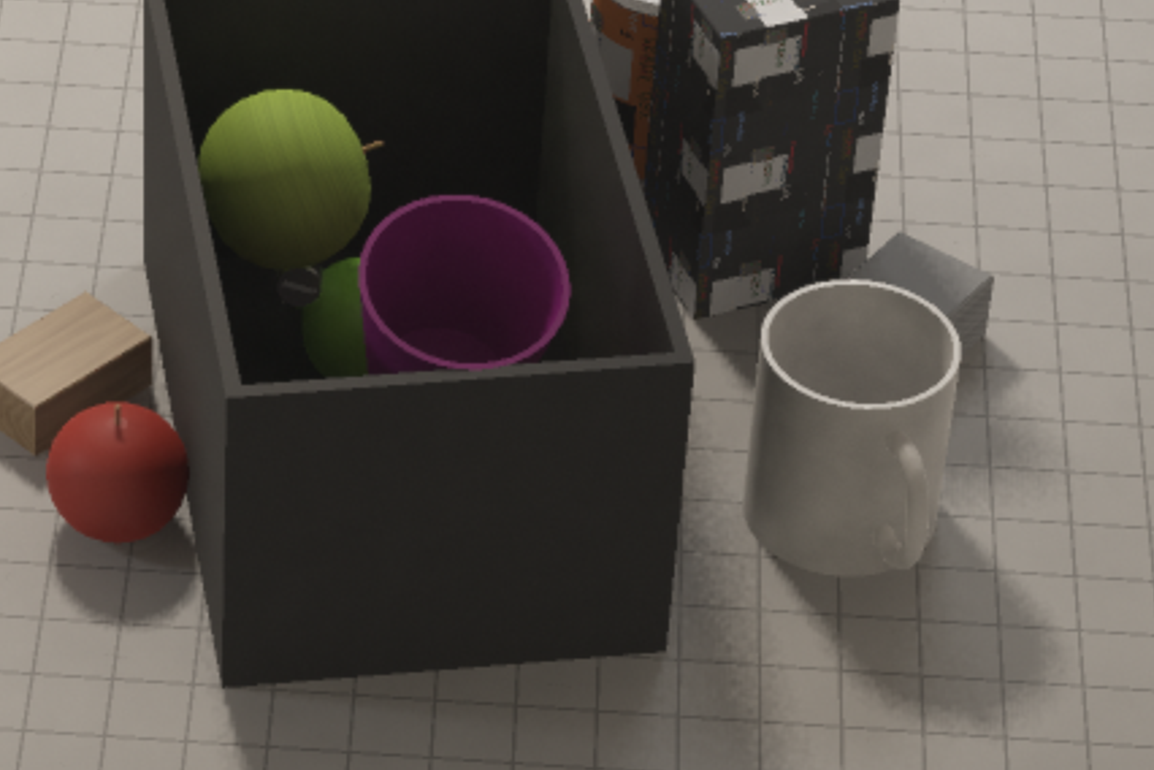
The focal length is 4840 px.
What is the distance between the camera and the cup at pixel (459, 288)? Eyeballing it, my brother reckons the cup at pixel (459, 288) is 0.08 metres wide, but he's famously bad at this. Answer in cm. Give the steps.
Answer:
True size: about 8.9 cm
Edges: (362, 288), (567, 275)
Size in pixels = sqrt((567 - 362)^2 + (288 - 275)^2) = 205 px
Depth = focal length * true size / size in pixels = 4840 * 8.9 / 205 = 210.1 cm
